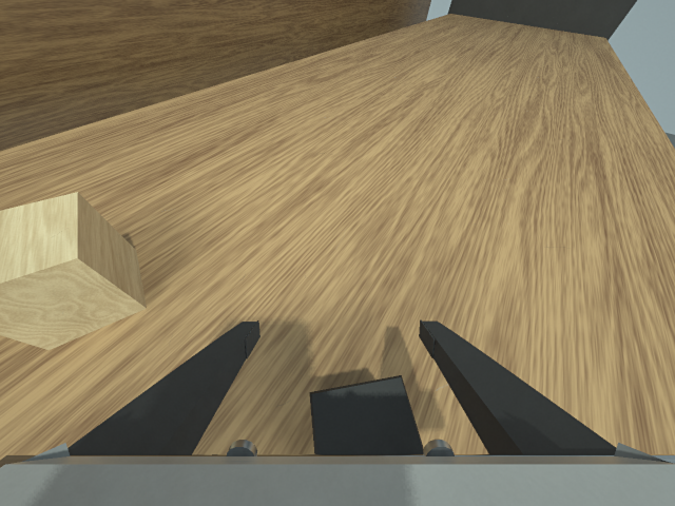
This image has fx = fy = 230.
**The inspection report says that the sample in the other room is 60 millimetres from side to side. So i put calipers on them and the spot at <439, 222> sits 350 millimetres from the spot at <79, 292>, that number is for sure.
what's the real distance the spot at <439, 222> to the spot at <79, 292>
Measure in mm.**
350 millimetres

